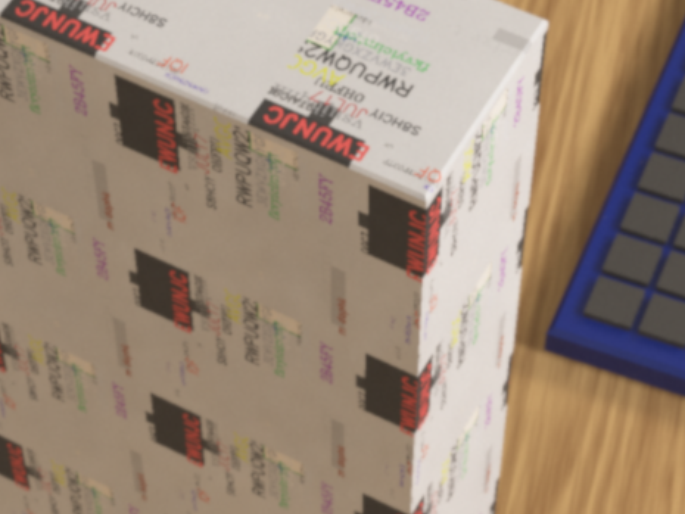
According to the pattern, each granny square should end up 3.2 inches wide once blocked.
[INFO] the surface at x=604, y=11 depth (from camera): 35.7 inches
